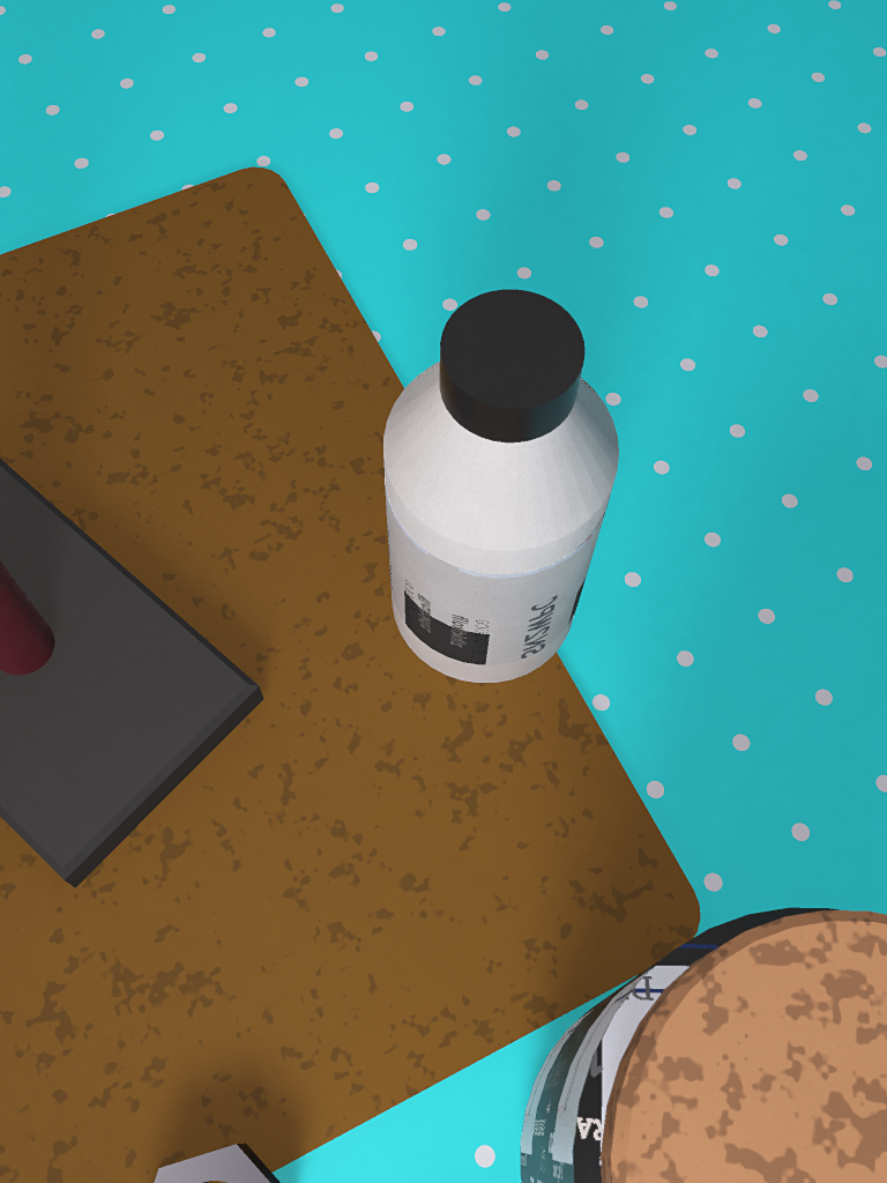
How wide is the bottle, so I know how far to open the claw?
I'd put it at 53 millimetres.
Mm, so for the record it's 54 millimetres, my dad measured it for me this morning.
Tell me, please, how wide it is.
54 millimetres, going by the figure you gave.
